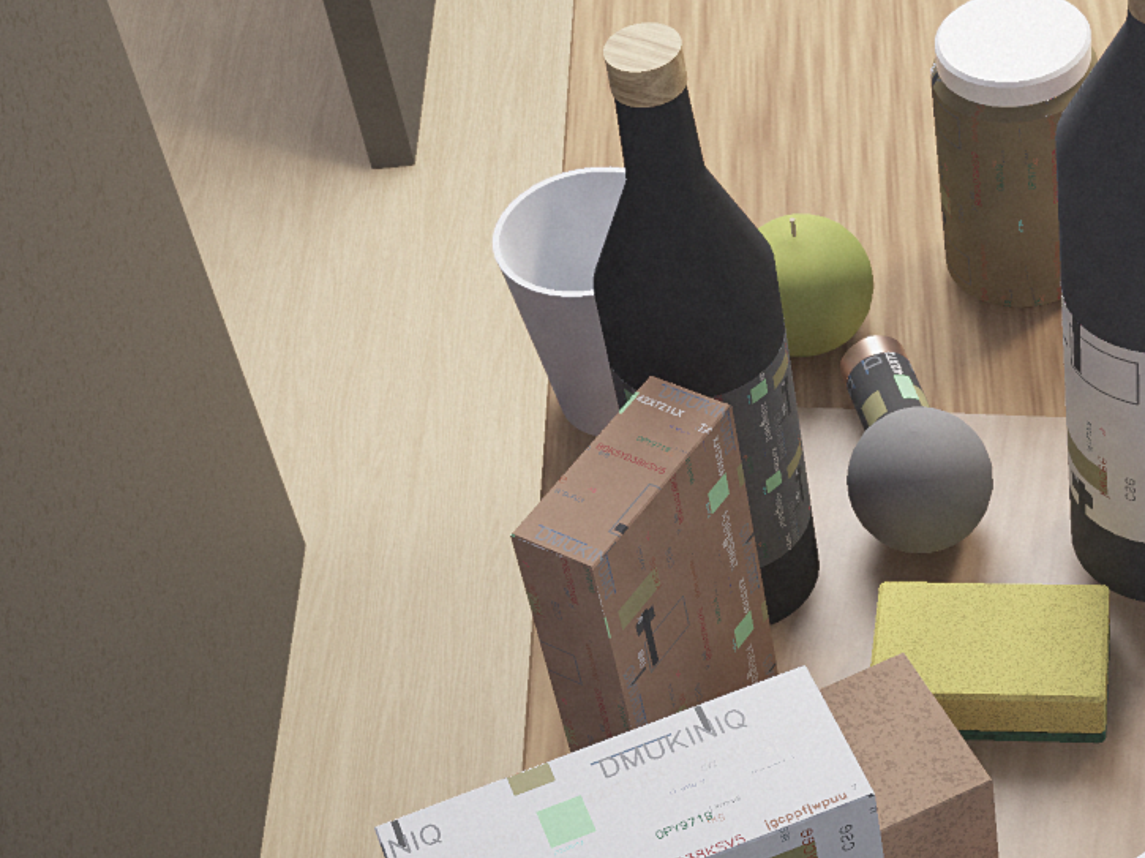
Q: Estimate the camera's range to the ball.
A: 115.4 centimeters
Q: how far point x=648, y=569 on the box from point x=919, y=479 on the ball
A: 18.6 centimeters
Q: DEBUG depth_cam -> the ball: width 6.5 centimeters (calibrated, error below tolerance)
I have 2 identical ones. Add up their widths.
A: 13 centimeters
